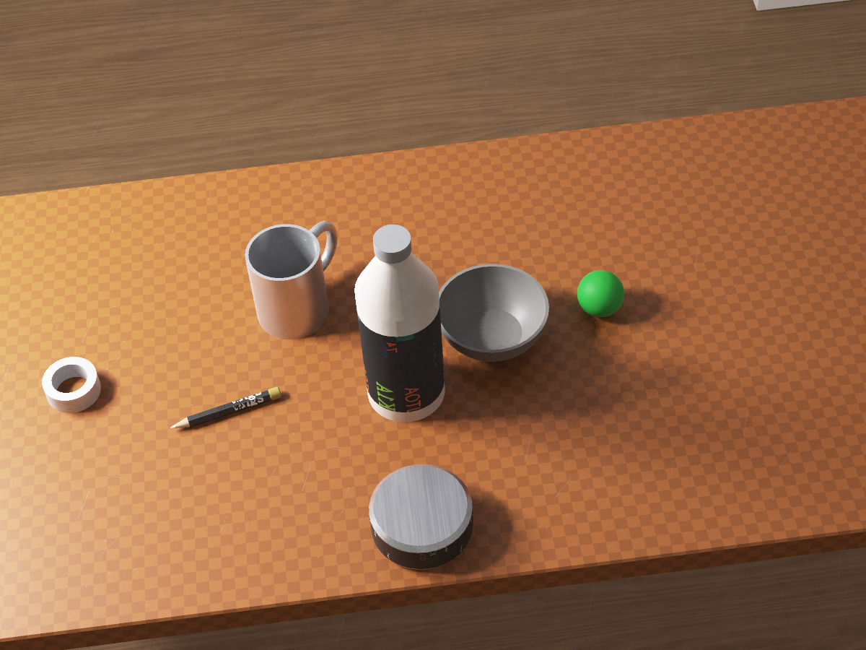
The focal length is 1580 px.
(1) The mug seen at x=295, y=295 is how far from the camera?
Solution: 1.41 m
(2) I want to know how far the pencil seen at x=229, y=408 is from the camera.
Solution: 1.4 m
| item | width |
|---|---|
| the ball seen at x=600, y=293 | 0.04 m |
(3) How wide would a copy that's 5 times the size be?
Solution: 0.2 m
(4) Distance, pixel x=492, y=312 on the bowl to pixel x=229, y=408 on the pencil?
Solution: 0.25 m
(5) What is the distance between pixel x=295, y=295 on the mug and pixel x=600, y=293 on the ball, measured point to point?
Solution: 0.26 m
